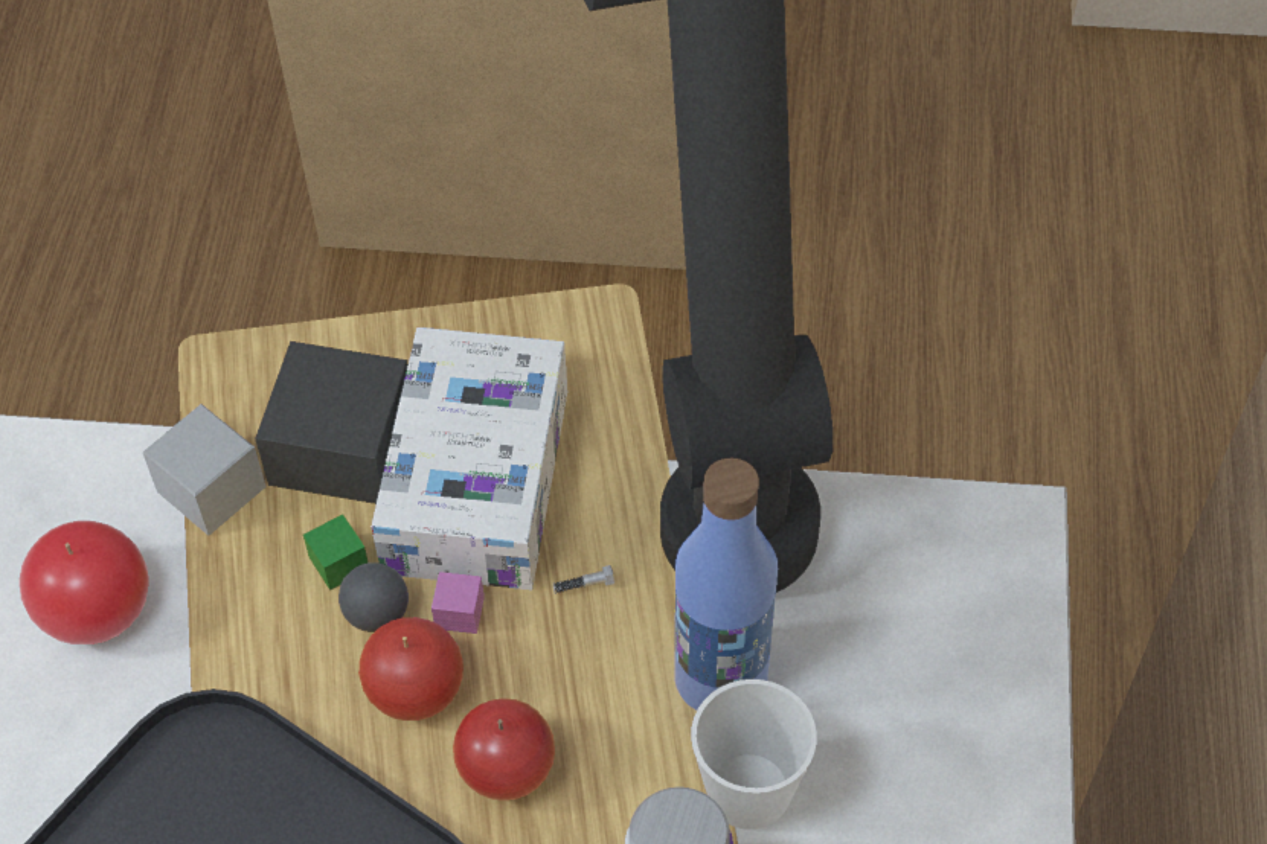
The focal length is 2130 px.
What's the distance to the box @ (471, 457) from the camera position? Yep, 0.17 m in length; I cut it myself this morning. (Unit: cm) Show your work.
Physical span = 17.0 cm, as given
Endpoints: (449, 571), (491, 336)
Span in pixels = √((491 - 449)² + (571 - 336)²) = 239 px
Distance from the camera = focal length × physical span / span in pixels = 2130 × 17.0 / 239 = 151.5 cm
